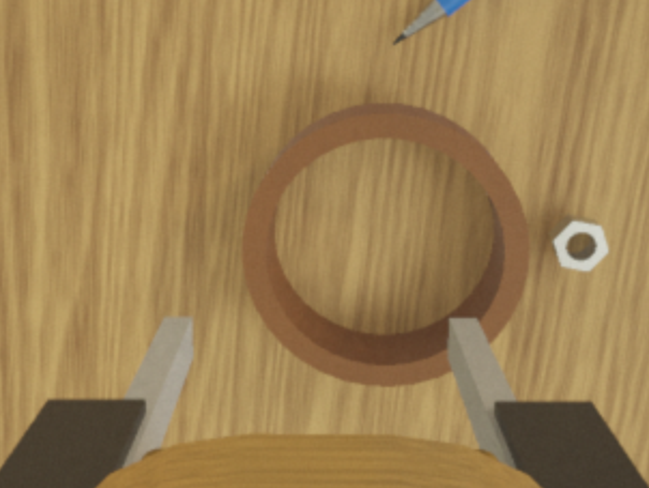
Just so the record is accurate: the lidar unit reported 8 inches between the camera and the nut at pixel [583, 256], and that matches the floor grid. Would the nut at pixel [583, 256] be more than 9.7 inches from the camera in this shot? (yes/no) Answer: no
